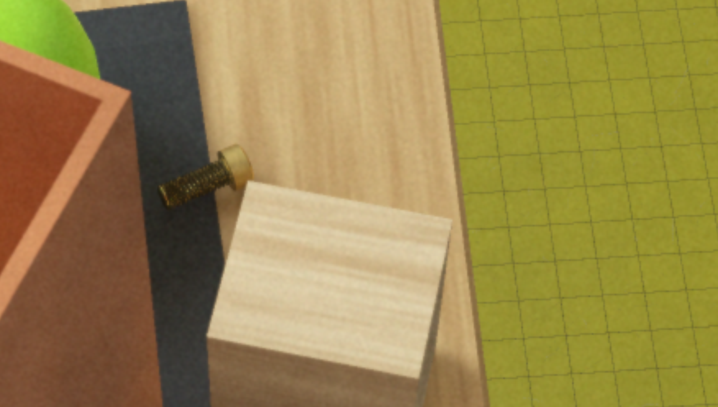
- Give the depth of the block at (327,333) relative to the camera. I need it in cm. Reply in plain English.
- The depth is 56.6 centimeters.
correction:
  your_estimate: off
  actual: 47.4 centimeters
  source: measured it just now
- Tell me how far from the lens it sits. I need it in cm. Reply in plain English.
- From what you told me, 47.4 centimeters.
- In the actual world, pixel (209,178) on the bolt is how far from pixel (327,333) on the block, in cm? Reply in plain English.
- 8.6 centimeters
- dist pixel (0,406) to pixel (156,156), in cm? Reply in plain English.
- I get 17 centimeters.
